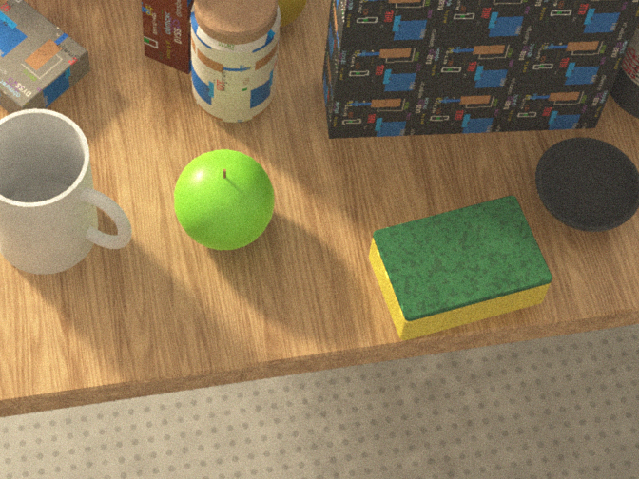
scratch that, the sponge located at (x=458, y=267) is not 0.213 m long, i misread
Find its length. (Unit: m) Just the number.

0.117

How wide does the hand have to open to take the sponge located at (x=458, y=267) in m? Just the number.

0.08

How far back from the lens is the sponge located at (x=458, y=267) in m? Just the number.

1.077

